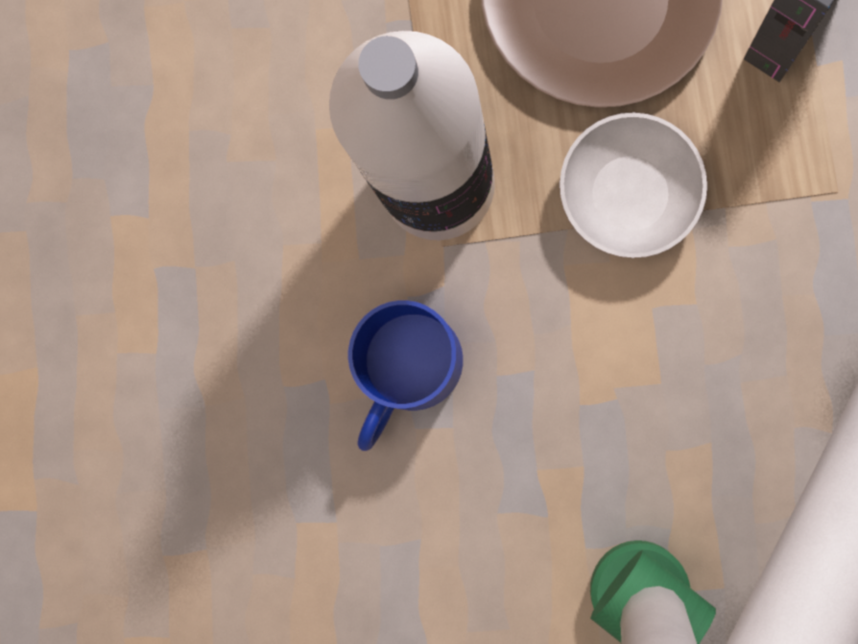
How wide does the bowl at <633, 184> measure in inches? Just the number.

4.3

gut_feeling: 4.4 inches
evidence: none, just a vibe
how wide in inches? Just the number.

4.3

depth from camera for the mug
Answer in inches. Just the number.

37

